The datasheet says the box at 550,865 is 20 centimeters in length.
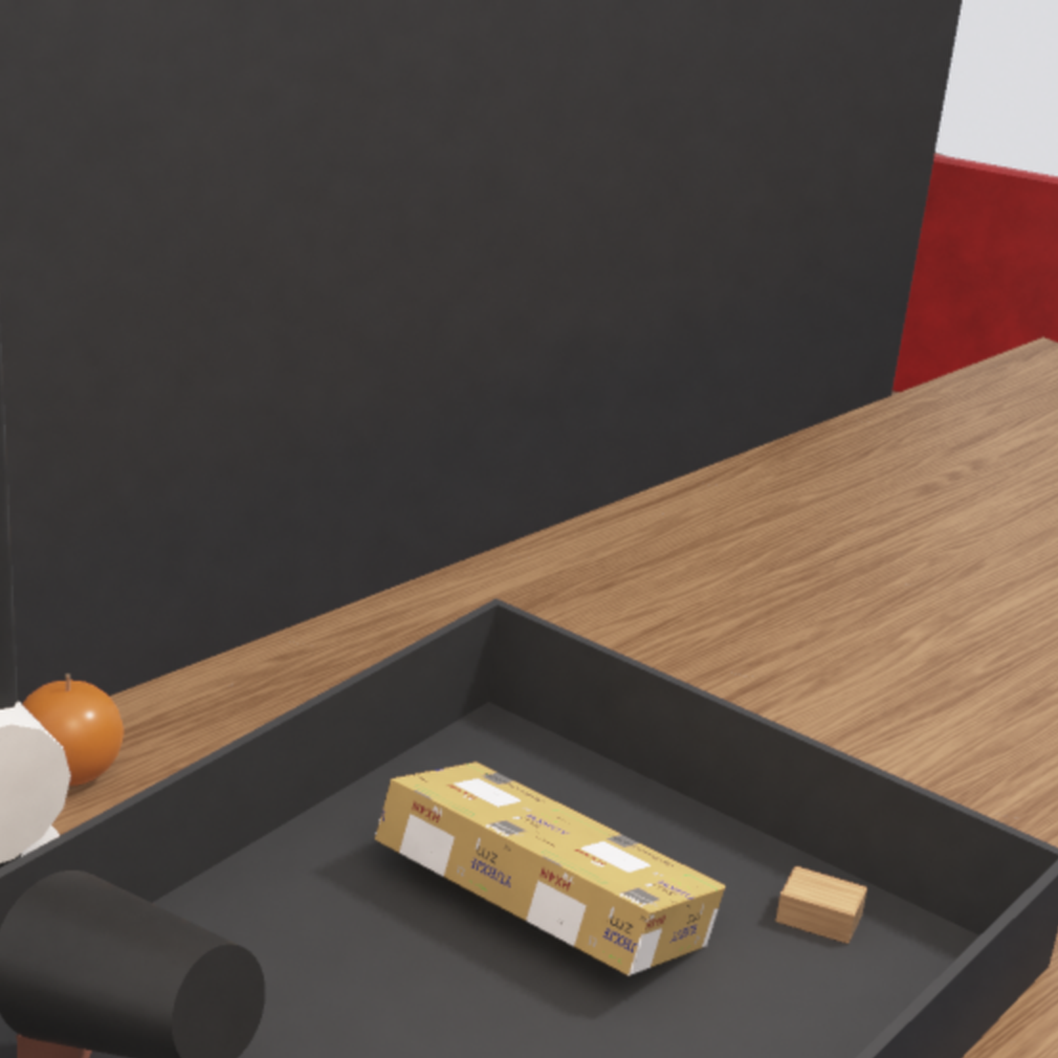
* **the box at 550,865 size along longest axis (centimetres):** 20
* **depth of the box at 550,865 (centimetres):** 120.3
